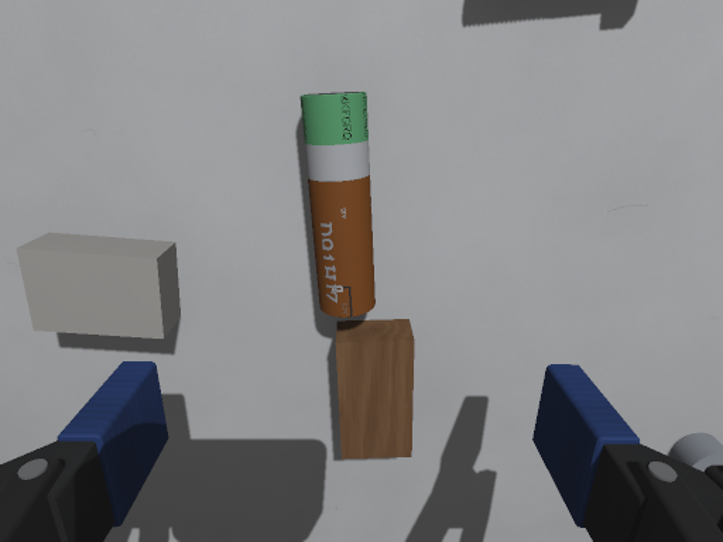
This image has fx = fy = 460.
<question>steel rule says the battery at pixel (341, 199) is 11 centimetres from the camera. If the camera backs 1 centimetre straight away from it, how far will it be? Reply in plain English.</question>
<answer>Going by the figure you gave, it's 12 centimetres.</answer>
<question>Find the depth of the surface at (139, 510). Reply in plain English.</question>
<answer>Along the camera's viewing axis, the surface at (139, 510) is 16.9 centimetres out.</answer>
